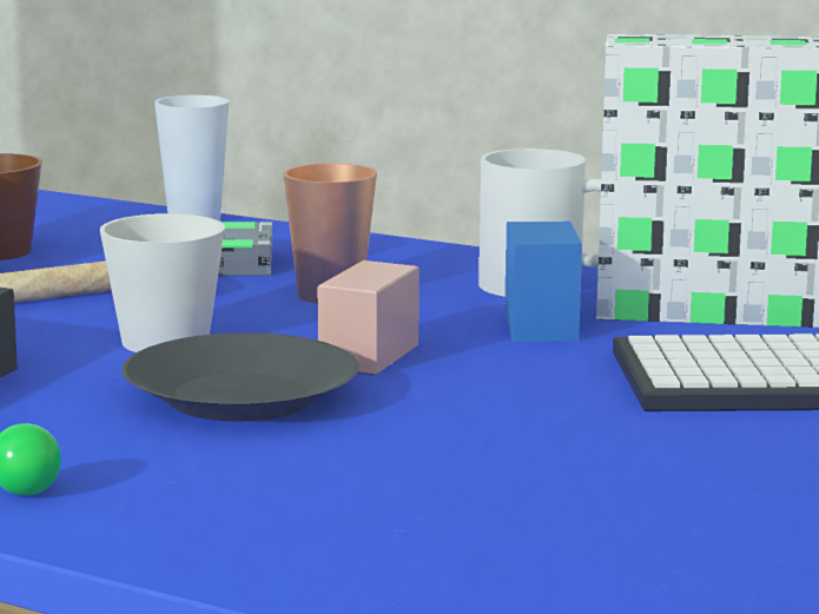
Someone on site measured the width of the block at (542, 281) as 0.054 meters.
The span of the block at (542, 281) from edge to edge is 0.054 meters.
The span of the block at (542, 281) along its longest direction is 0.093 meters.
